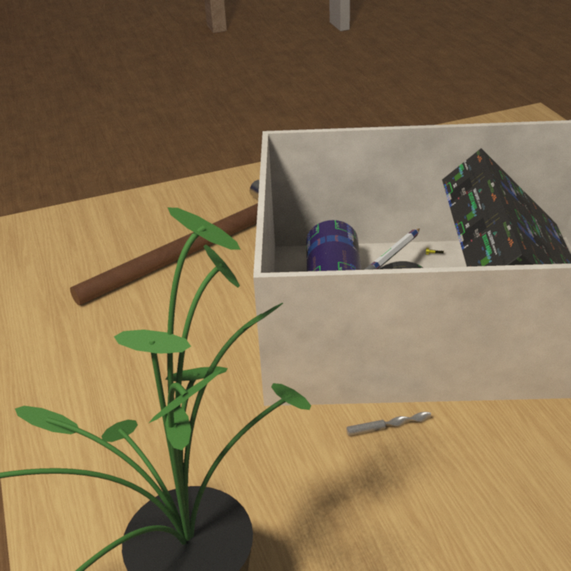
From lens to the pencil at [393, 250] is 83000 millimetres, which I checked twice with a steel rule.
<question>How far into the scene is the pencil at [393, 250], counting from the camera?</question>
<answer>Roughly 989 millimetres. The 83000 millimetres figure must have the wrong number or unit.</answer>
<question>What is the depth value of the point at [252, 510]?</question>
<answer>769 millimetres.</answer>
